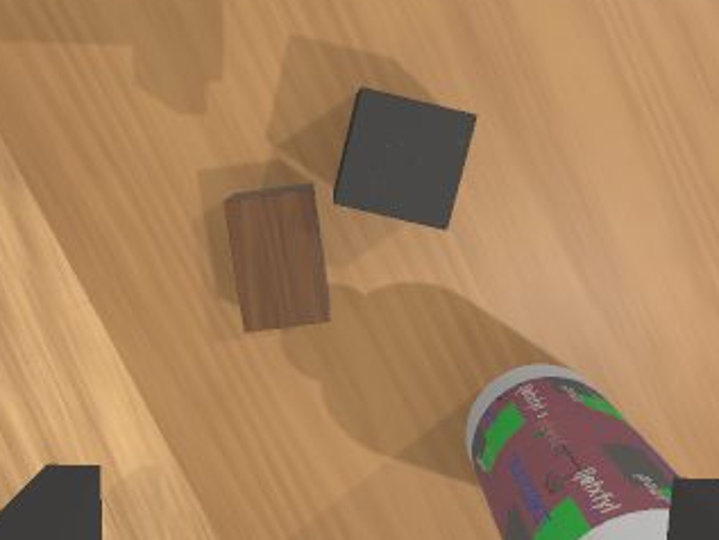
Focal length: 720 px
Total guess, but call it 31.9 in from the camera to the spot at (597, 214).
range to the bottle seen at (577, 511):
8.2 in
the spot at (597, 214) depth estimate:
11.7 in
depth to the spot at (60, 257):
11.6 in
